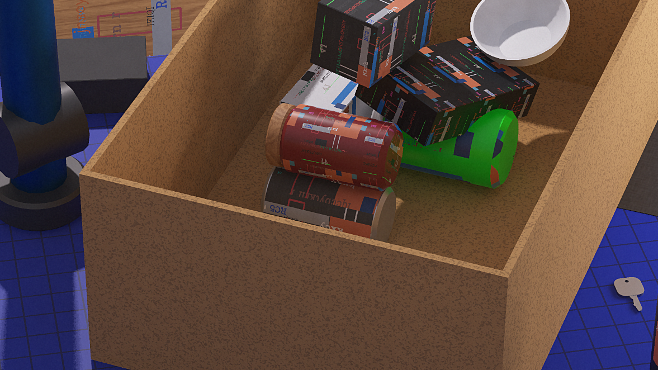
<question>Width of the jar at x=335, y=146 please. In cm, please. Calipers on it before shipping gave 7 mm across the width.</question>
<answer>7 mm can't be right. It looks like about 7 centimetres.</answer>
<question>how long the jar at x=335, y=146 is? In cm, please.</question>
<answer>~13 centimetres</answer>
